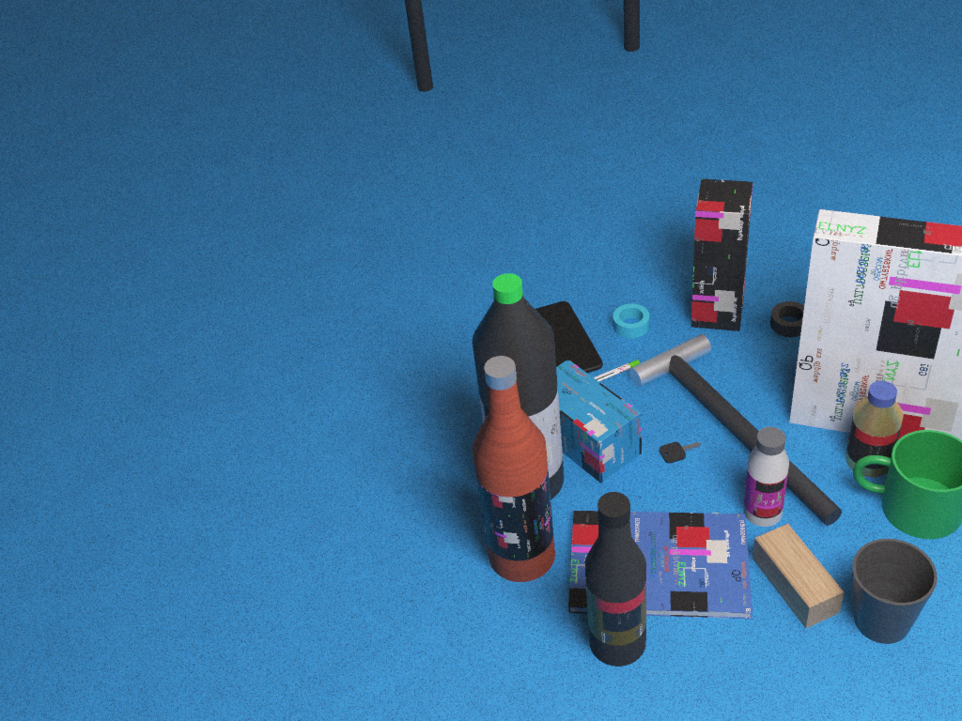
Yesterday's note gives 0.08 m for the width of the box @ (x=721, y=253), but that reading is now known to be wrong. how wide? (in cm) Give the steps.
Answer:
Depth ≈ 148.3 cm
Opposite edges: (695, 252), (746, 256)
Apparent size = √((746 − 695)² + (256 − 252)²) = 51 px
Focal length ≈ 1170 px
True size = depth × apparent size / focal length = 148.3 × 51 / 1170 = 6.5 cm
